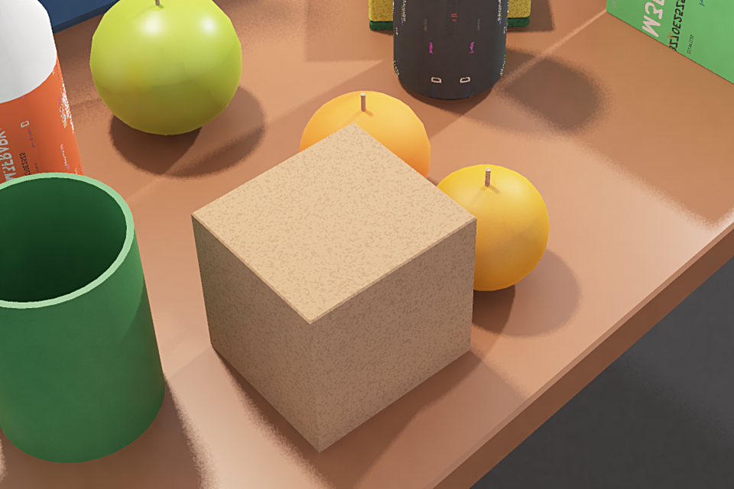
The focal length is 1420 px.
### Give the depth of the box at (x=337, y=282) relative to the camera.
Around 589 millimeters

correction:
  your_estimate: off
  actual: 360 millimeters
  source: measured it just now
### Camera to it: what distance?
360 millimeters

